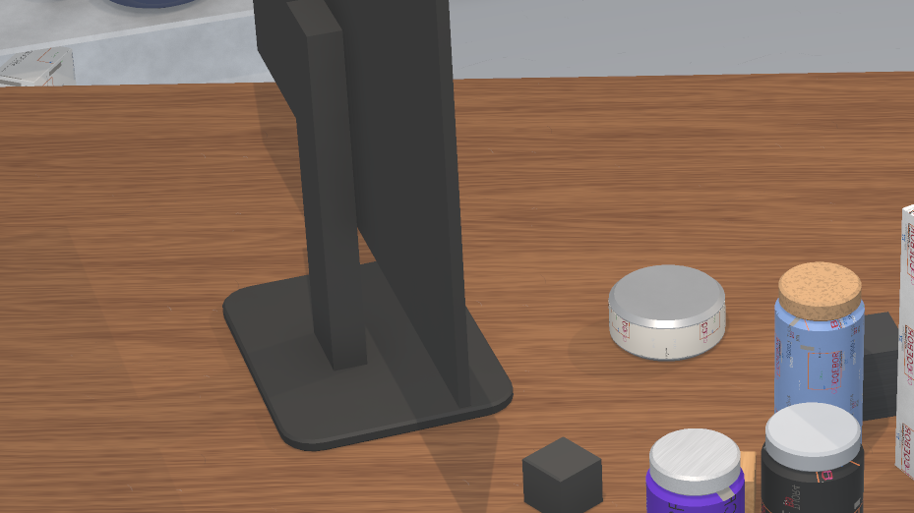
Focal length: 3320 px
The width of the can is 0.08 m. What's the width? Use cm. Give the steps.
Physical size = 8.0 cm, as given
Answer: 8.0 cm
